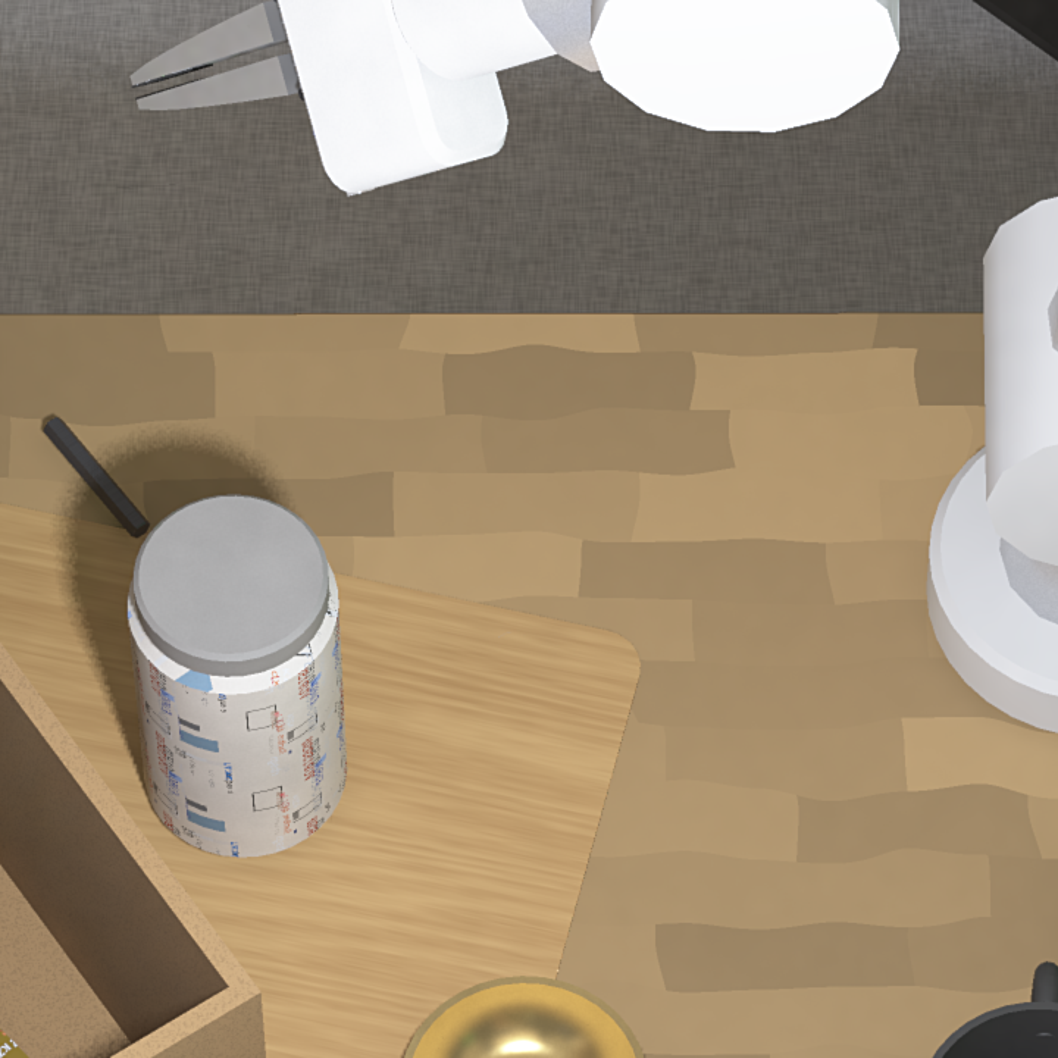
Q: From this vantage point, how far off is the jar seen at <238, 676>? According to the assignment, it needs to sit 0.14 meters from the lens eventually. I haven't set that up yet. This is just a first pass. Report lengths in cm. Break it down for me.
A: Actual size ≈ 7.4 cm
Opposite edges: (134, 681), (341, 670)
Size in pixels = √((341 - 134)² + (681 - 670)²) = 207 px
Focal length ≈ 7360 px
Distance = focal length · actual size / size in pixels = 7360 · 7.4 / 207 = 263.1 cm
